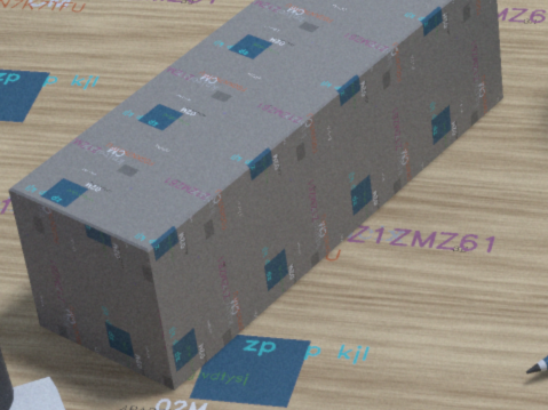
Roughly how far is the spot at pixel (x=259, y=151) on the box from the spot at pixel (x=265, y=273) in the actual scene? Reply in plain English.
It comes to 52 mm.
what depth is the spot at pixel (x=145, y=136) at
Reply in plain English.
Close to 908 mm.
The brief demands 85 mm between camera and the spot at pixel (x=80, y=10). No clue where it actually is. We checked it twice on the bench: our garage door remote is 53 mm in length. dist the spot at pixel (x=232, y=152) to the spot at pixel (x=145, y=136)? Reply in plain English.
Around 36 mm.
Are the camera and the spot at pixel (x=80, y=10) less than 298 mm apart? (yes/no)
No
